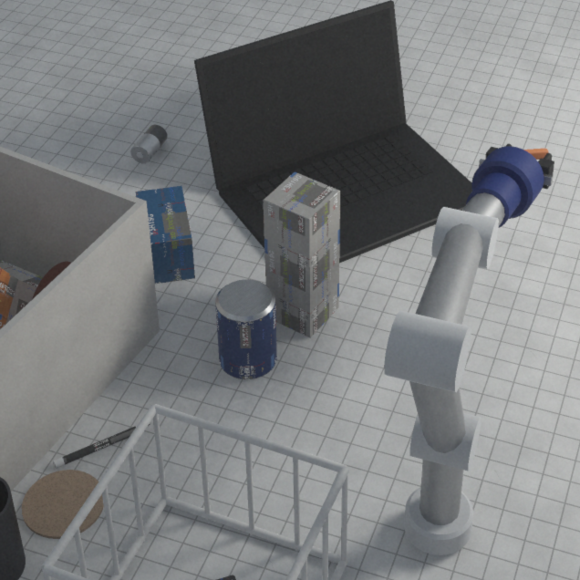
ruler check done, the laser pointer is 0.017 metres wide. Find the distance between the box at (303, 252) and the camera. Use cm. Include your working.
Physical span ≈ 9.6 cm
Edge pixels: (264, 255), (338, 255)
Apparent span = 338 - 264 = 74 px
Focal length ≈ 1270 px
Distance = focal length · physical span / apparent span = 1270 · 9.6 / 74 = 164.8 cm
